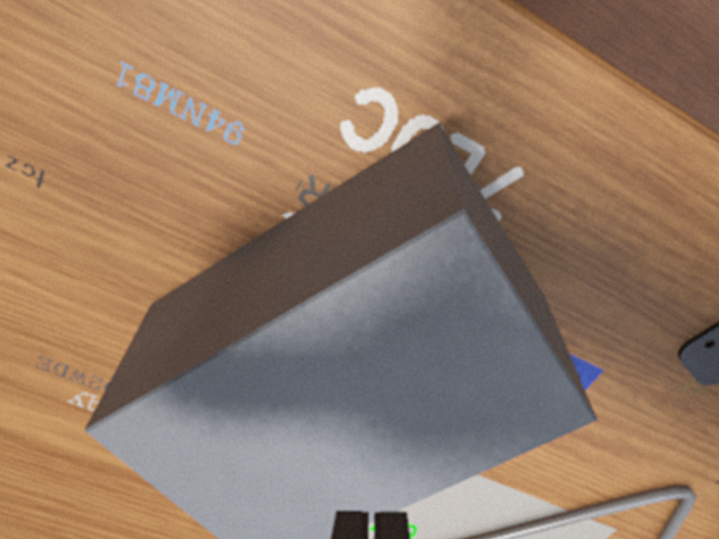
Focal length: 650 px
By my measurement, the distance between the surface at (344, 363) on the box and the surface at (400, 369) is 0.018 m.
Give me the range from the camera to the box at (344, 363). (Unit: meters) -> 0.207 m
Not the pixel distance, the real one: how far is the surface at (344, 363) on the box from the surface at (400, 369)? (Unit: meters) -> 0.018 m
